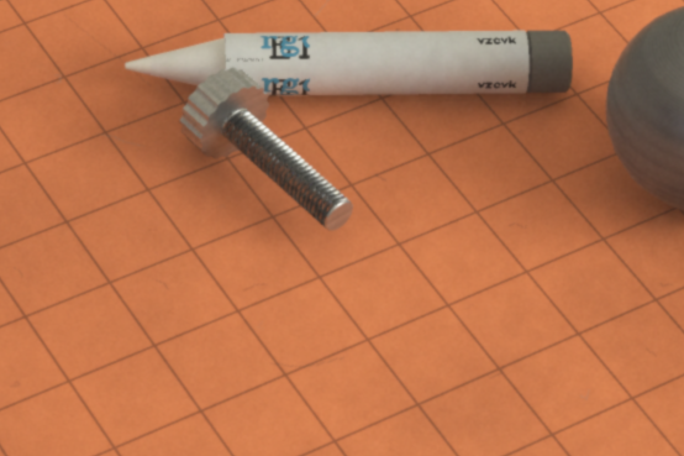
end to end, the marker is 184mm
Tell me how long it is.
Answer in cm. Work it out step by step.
Physical size = 18.4 cm, as given
So the length is 18.4 cm.
